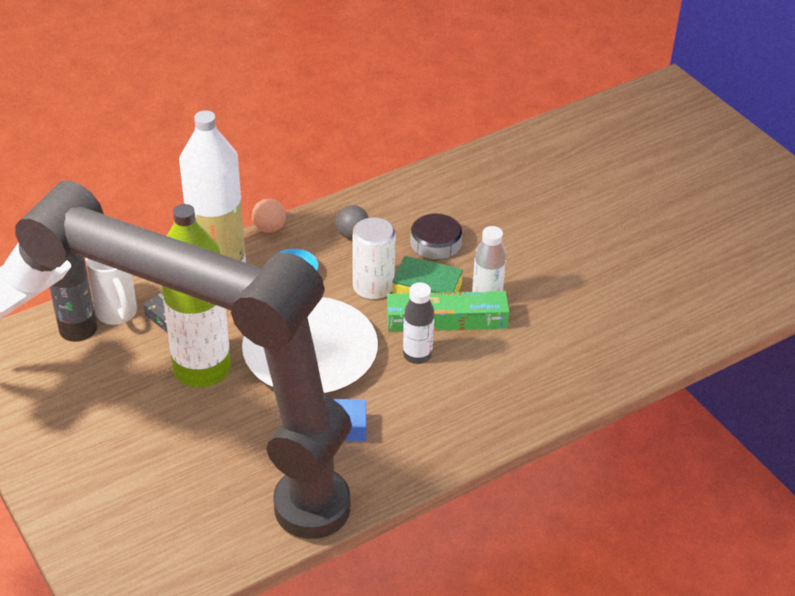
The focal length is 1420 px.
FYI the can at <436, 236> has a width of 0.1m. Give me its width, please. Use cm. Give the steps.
Real span ≈ 10.0 cm (from the question)
So the width is 10.0 cm.
